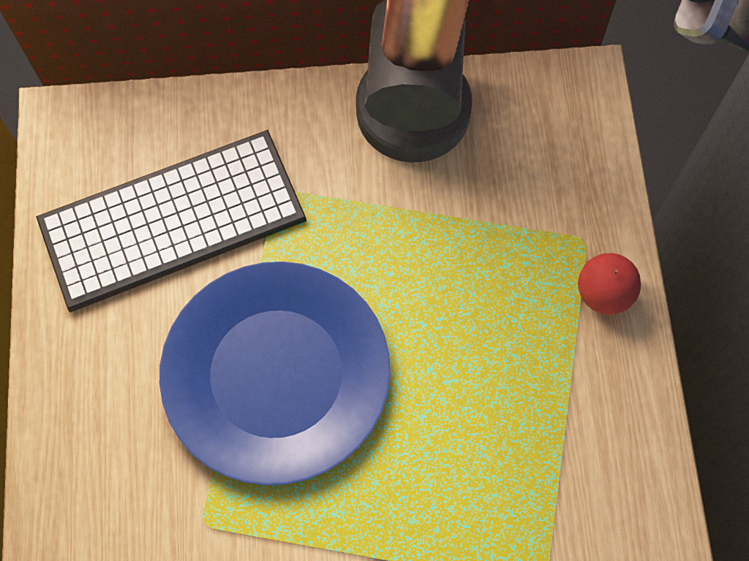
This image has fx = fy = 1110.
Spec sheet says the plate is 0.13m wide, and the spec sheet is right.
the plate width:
0.13m
